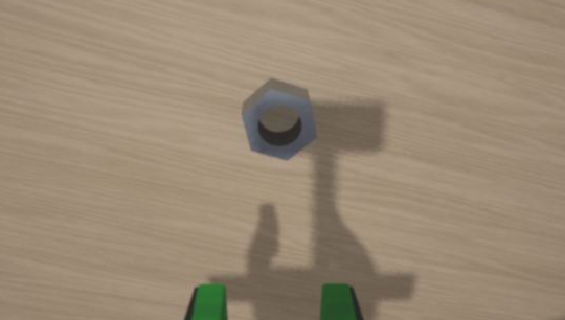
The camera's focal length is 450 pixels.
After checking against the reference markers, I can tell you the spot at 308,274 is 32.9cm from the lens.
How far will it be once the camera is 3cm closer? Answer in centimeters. 29.9cm
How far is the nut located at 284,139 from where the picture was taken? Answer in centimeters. About 26.5cm
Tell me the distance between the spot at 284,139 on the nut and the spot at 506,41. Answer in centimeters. About 13.7cm
